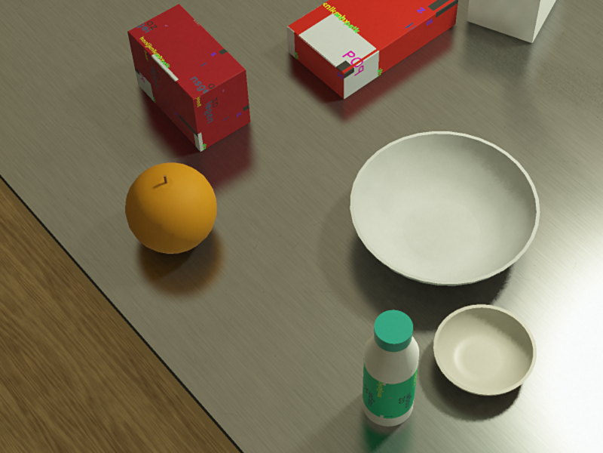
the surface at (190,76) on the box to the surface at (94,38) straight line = 19.2 cm
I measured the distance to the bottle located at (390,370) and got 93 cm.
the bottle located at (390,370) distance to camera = 93 cm
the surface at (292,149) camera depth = 118.3 cm
